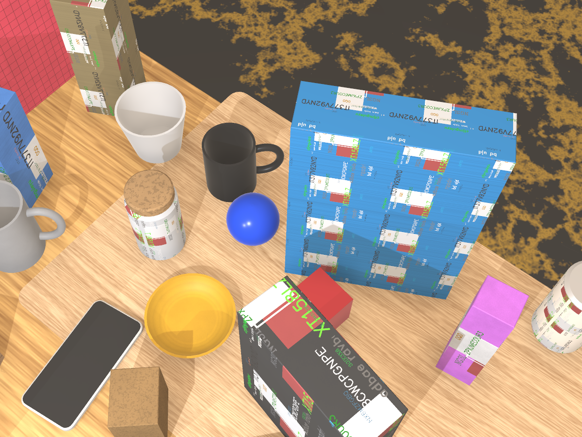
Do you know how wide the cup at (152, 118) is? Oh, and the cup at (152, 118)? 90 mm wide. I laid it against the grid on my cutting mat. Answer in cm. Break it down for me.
True size = 9.0 cm, as given
No estimate is needed, so the answer is 9.0 cm.
